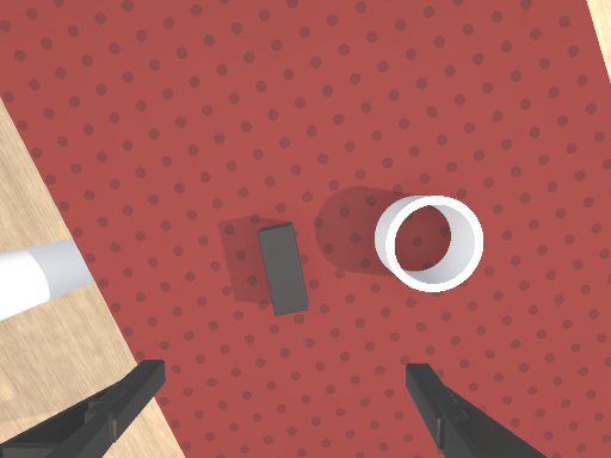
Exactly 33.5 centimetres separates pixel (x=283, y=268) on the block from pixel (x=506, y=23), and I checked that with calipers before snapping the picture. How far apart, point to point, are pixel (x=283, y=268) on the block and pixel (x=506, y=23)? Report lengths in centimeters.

33.5

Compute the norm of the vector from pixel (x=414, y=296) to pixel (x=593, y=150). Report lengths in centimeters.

24.3

